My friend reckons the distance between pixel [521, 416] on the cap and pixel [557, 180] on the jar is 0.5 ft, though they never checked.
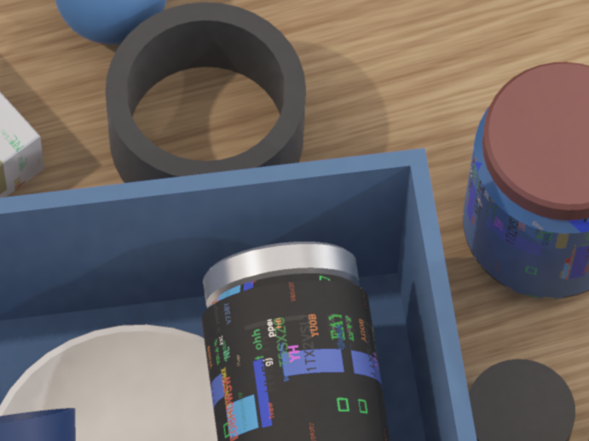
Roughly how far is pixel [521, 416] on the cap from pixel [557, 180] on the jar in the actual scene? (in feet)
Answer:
0.4 ft
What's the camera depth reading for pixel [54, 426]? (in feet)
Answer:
4.2 ft
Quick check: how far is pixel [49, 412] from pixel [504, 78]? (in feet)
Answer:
1 ft
